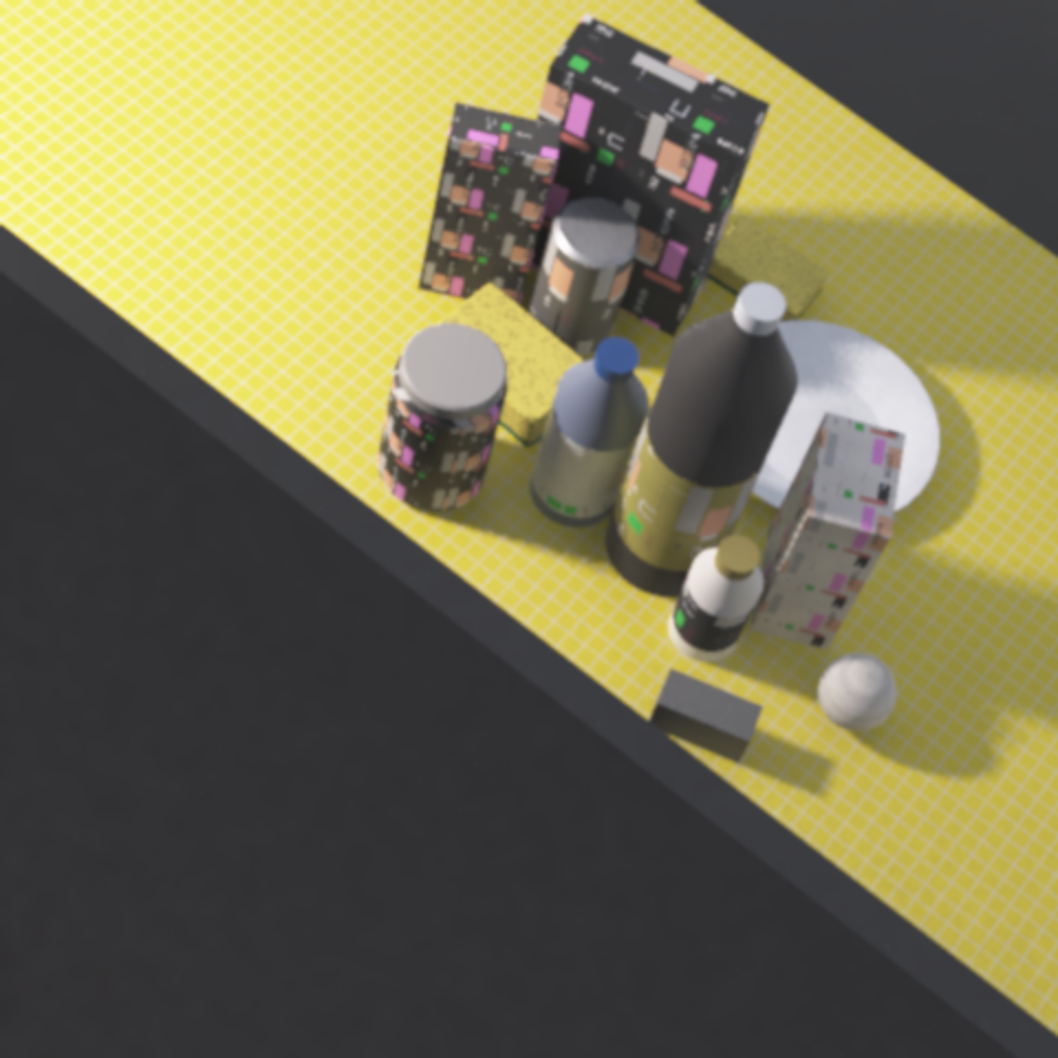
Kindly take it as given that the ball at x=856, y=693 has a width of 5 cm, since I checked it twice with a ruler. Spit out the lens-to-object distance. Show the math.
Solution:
True size = 5.0 cm (given)
Edge pixels: (818, 692), (895, 692)
Size in pixels = 895 - 818 = 77 px
Focal length ≈ 2320 px
Distance = focal length · true size / size in pixels = 2320 · 5.0 / 77 = 150.6 cm
